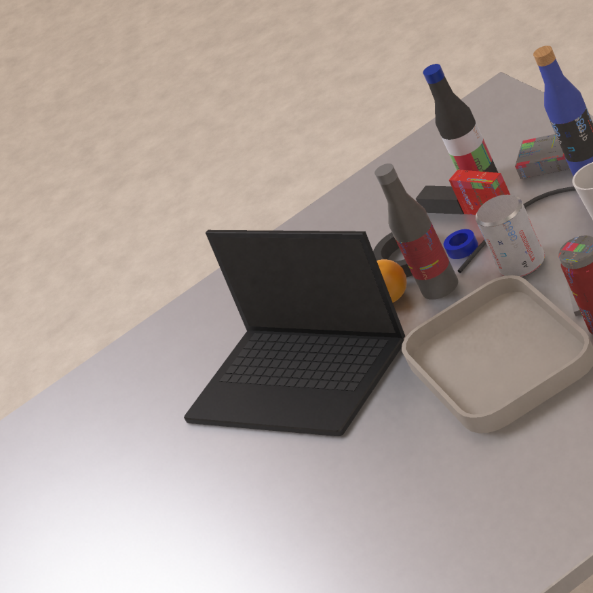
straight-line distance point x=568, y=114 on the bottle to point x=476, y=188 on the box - 0.6 feet.
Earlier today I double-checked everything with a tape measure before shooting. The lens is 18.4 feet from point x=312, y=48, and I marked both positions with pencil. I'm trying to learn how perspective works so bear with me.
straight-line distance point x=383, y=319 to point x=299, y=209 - 6.3 feet.
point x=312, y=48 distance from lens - 18.4 feet.
